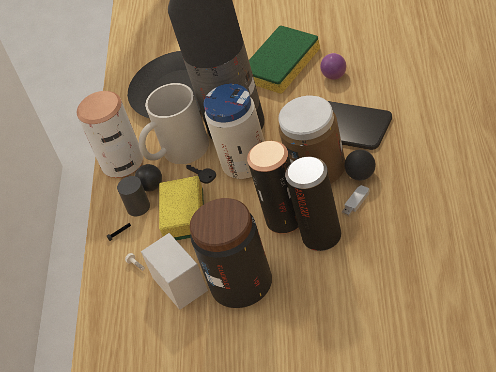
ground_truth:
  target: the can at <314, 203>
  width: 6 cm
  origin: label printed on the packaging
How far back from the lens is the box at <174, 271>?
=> 155 cm
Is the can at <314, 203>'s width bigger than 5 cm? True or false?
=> true
